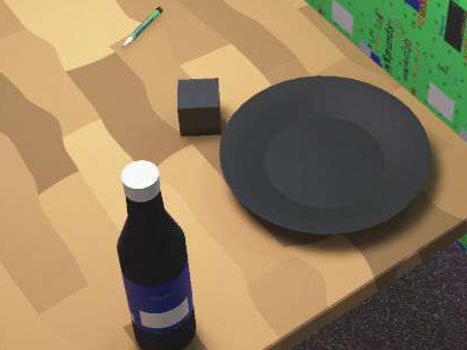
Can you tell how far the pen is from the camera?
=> 129 centimeters
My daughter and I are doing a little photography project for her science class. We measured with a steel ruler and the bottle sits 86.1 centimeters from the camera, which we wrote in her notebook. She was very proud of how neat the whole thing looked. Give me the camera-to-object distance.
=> 86.1 centimeters
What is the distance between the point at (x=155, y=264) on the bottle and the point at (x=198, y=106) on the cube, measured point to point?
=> 30 centimeters
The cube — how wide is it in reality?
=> 4.8 centimeters
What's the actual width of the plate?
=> 23.5 centimeters
